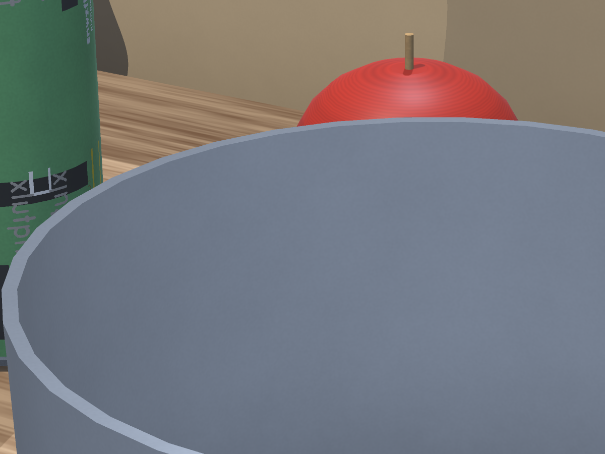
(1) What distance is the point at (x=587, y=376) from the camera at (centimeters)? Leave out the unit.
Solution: 52.5
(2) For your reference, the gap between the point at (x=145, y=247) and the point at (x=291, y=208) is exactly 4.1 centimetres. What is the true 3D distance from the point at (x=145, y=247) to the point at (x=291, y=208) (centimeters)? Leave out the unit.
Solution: 4.1
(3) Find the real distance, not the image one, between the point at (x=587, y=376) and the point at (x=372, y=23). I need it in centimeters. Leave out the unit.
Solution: 27.2
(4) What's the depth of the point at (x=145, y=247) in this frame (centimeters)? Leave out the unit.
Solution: 51.6
